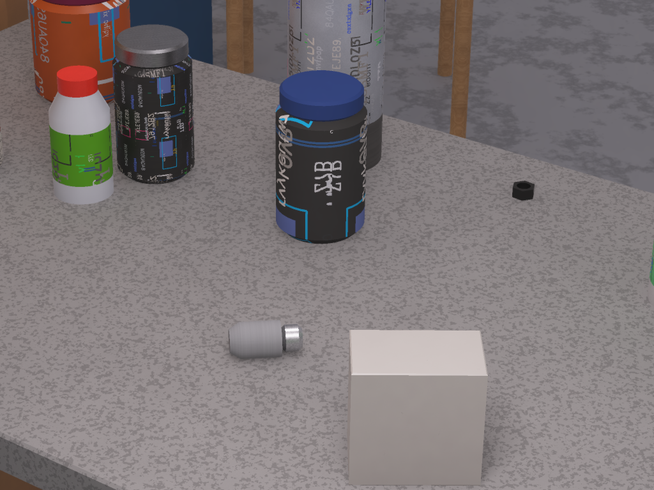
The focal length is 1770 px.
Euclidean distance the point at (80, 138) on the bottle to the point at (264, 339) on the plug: 0.266 meters.
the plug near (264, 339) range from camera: 1.145 meters.
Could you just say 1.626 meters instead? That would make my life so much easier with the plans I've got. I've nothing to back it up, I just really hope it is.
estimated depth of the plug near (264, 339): 1.145 meters.
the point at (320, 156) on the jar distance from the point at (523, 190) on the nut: 0.187 meters.
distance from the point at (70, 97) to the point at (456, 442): 0.452 meters.
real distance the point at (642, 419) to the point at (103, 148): 0.469 meters.
